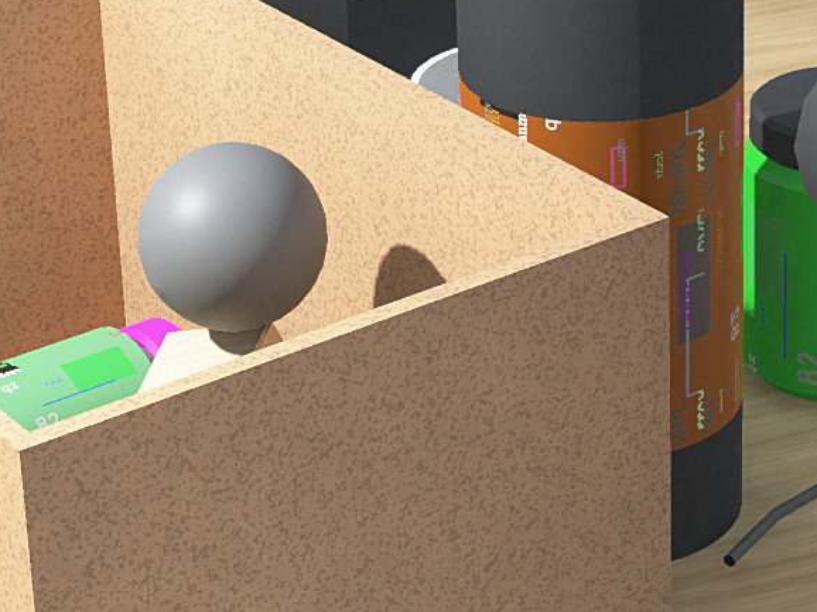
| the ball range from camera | 952 millimeters |
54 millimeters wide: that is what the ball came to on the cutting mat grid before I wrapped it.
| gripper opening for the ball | 54 millimeters |
